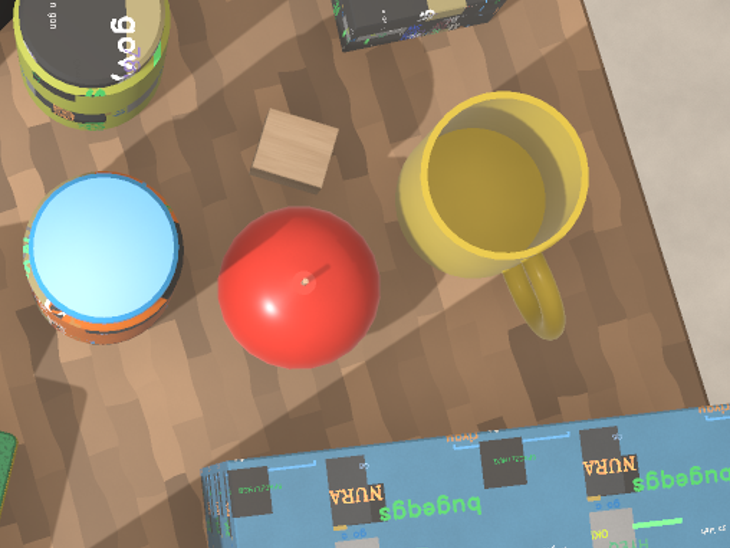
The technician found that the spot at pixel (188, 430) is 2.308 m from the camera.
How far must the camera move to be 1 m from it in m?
1.308 m

